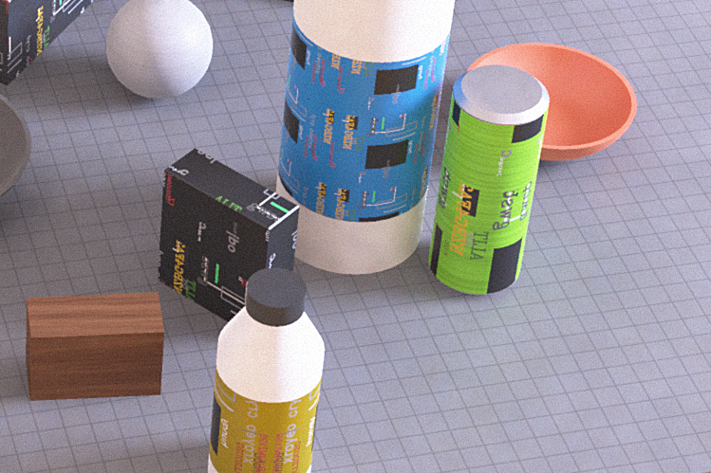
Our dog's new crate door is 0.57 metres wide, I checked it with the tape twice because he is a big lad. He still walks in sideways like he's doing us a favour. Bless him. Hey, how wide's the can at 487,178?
about 0.05 metres
